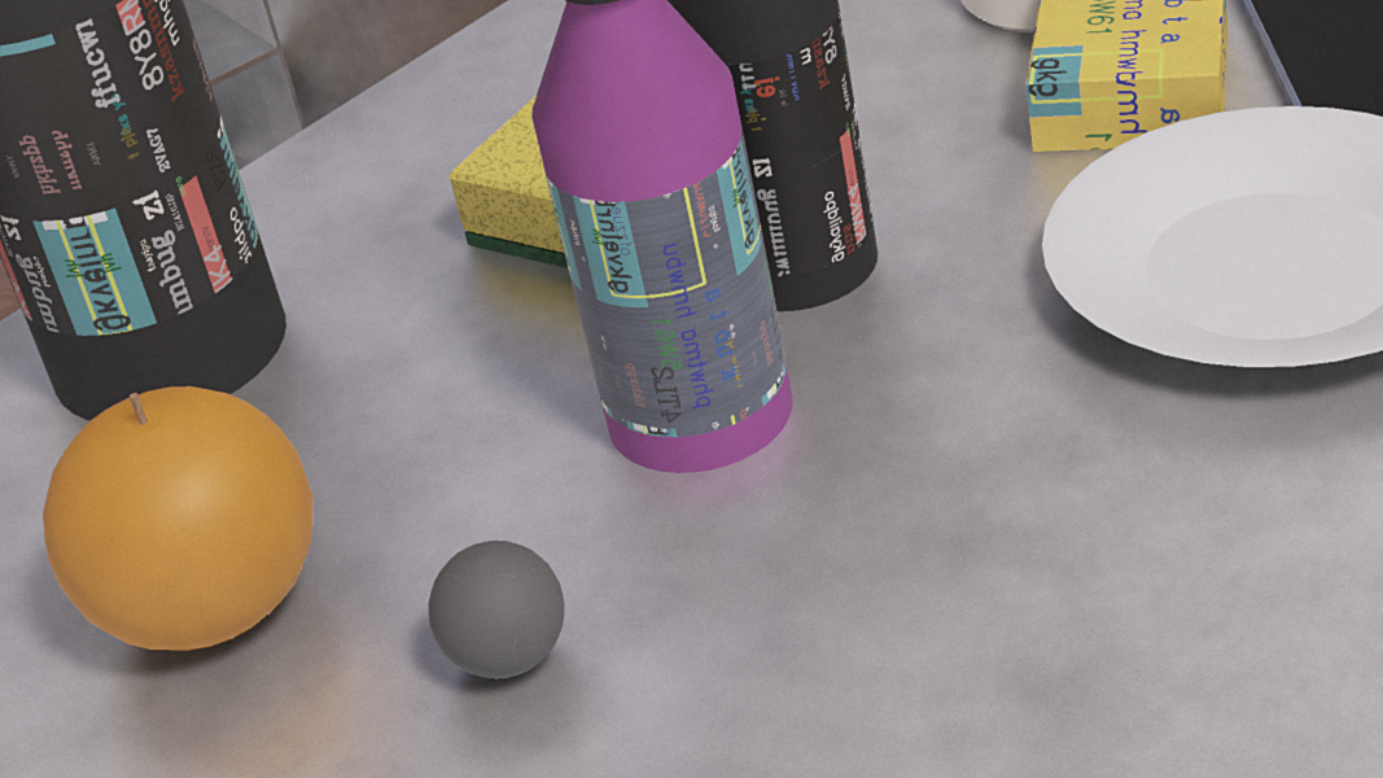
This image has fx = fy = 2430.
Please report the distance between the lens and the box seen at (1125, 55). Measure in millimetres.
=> roughly 878 mm
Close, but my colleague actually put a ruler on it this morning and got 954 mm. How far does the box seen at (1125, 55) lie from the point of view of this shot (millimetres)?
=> 954 mm
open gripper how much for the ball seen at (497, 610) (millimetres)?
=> roughly 42 mm
